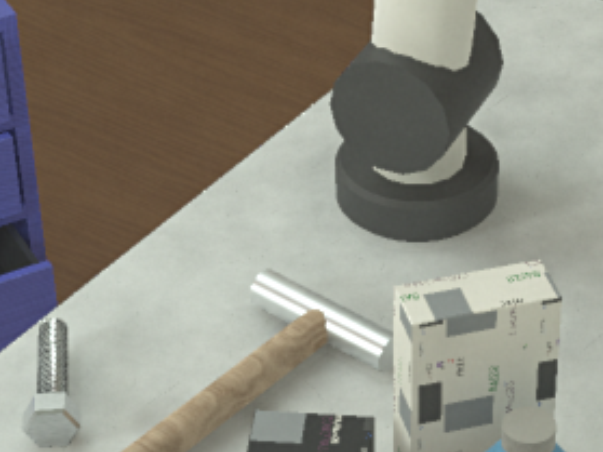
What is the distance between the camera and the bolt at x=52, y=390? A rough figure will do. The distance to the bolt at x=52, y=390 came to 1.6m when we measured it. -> 1.6m
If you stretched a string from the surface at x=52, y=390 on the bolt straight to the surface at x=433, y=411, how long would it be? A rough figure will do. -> Approx. 0.3m
